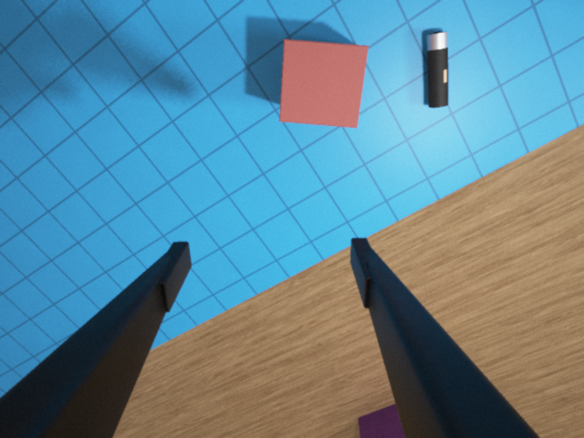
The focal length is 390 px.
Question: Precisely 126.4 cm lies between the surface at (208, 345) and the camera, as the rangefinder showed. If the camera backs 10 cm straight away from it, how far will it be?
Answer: 136.4 cm

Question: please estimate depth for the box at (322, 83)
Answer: 26 cm

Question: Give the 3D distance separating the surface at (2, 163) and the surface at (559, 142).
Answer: 109.2 cm

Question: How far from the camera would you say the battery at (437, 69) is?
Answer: 30.4 cm

